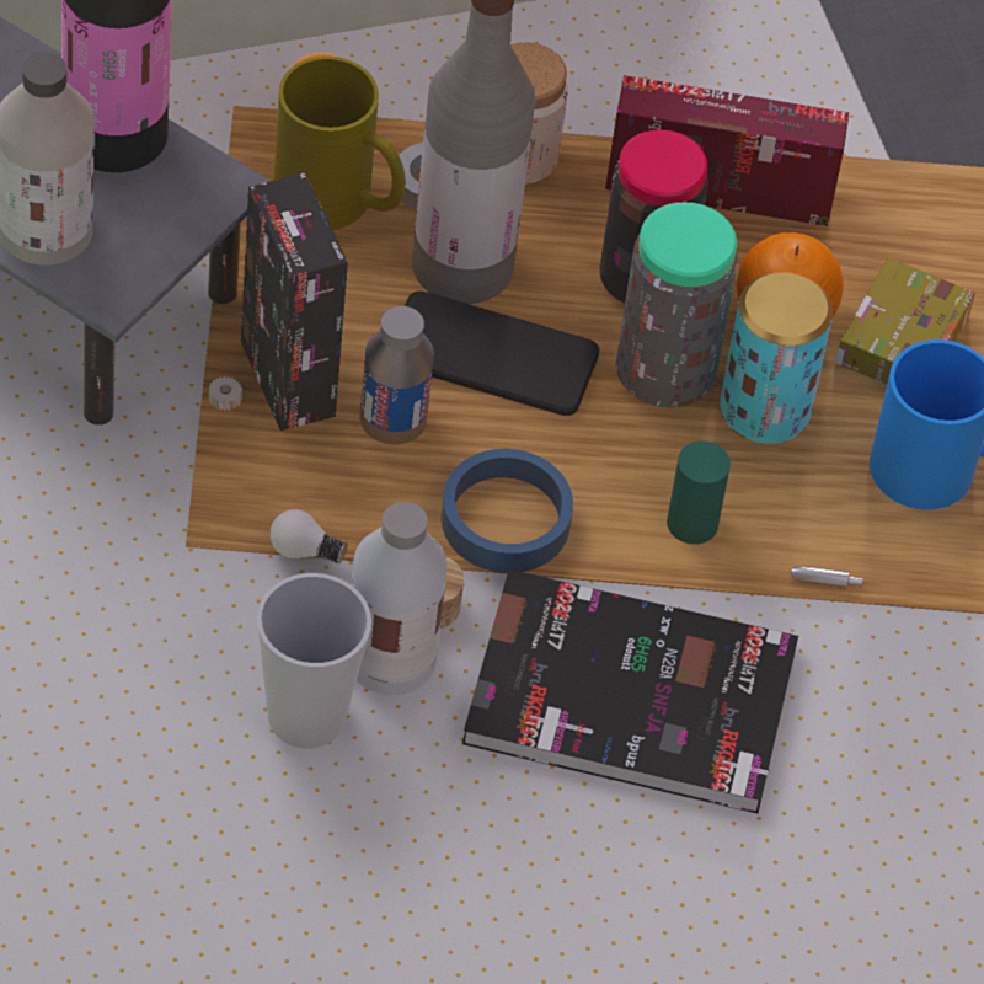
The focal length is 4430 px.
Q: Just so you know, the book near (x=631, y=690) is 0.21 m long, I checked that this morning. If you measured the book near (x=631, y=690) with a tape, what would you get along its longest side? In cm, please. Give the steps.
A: True size = 21.0 cm (from the question)
No estimate is needed, so the answer is 21.0 cm.
